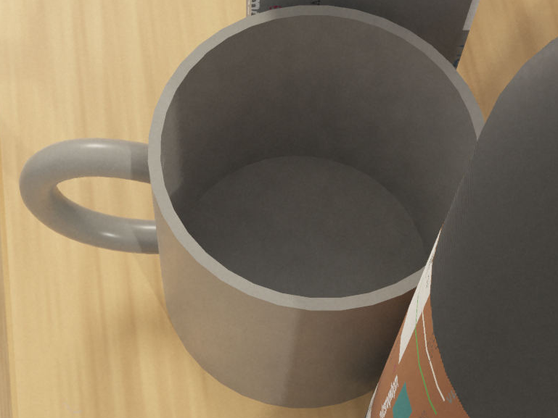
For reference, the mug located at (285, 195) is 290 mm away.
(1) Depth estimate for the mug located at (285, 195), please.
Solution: According to the information above, 290 mm.
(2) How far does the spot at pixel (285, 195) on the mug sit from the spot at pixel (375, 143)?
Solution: I get 27 mm.
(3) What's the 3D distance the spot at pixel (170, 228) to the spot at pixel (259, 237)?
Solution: 68 mm
